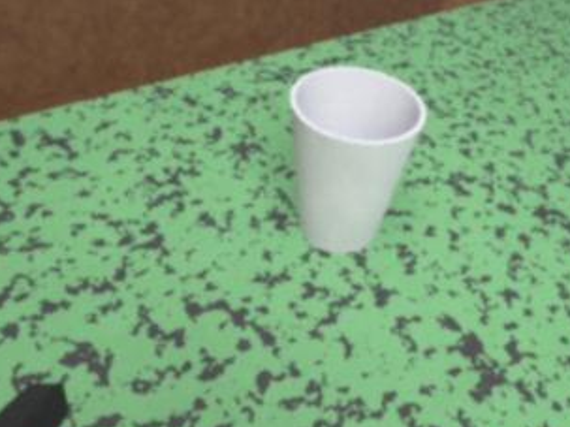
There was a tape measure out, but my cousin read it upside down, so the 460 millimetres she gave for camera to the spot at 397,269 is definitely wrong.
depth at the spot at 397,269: 378 millimetres
